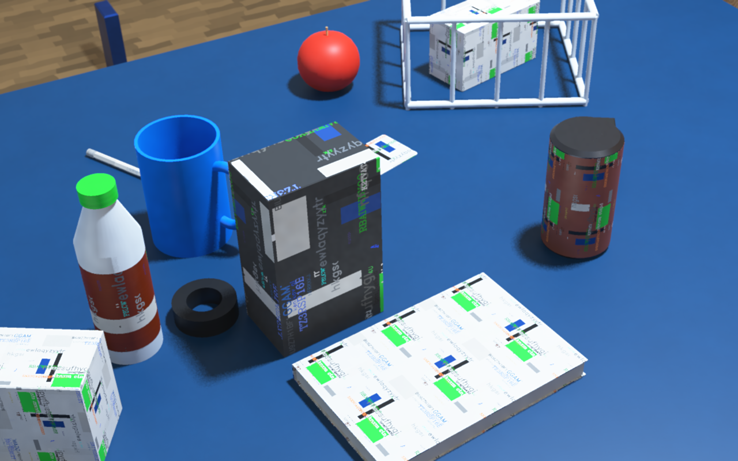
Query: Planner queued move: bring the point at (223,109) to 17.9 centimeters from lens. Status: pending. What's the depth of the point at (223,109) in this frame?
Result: It's about 123.3 centimeters away.
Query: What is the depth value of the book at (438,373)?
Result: That's 86.7 centimeters.
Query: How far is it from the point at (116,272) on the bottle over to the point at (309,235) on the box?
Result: That's roughly 15.7 centimeters.
